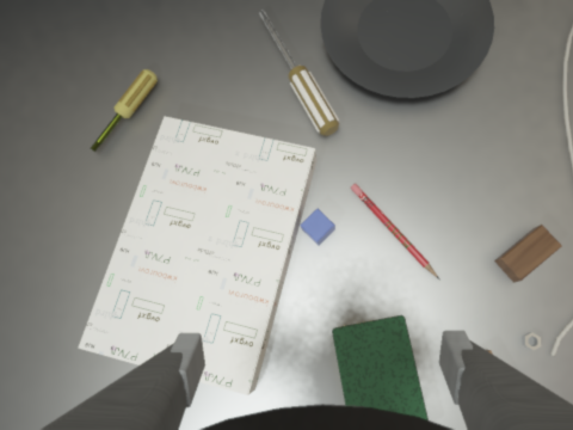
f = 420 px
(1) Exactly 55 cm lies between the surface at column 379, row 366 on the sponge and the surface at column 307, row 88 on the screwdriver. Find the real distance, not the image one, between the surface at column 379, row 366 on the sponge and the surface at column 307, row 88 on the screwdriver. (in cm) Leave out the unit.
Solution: 55
